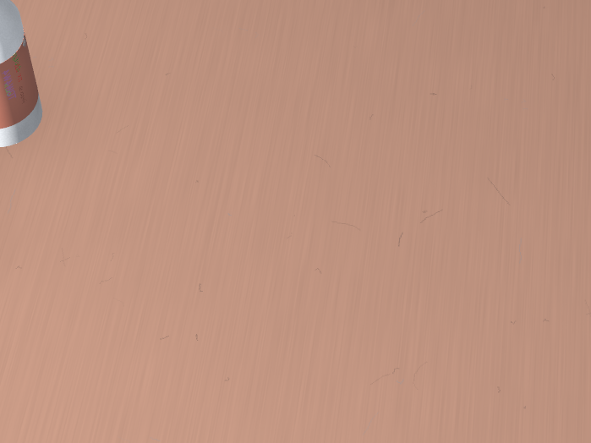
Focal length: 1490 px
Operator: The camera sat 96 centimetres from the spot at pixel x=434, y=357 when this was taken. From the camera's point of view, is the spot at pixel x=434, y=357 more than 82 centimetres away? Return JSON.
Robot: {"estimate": true}
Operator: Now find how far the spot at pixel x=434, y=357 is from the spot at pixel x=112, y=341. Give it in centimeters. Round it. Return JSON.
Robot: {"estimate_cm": 21}
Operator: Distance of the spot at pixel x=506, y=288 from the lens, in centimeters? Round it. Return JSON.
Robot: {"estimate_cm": 99}
